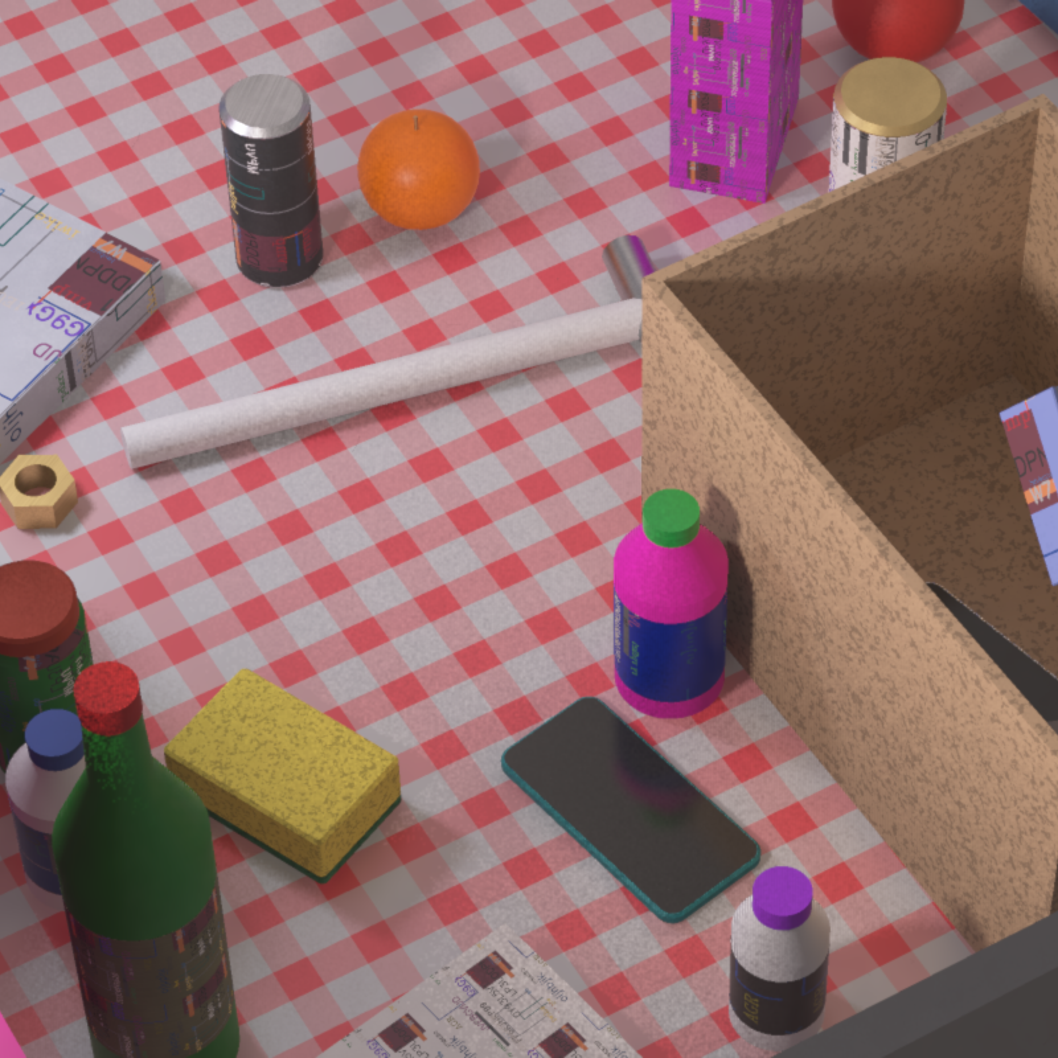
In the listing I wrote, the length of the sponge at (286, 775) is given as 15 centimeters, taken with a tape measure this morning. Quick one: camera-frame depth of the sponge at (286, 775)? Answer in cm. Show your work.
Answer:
Physical size ~ 15.0 cm (given)
Edges: (191, 718), (374, 830)
Size in pixels = sqrt((374 - 191)**2 + (830 - 718)**2) = 215 px
Focal length ~ 3950 px
Distance from the camera = focal length * physical size / size in pixels = 3950 * 15.0 / 215 = 275.6 cm
